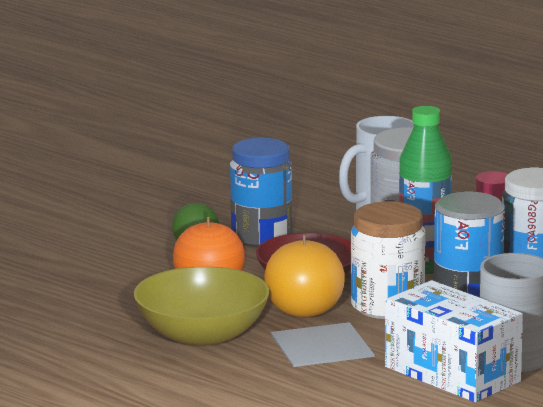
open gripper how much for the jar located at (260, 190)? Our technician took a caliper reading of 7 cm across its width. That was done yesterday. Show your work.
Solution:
Real span = 7.0 cm (your figure)
Answer: 7.0 cm
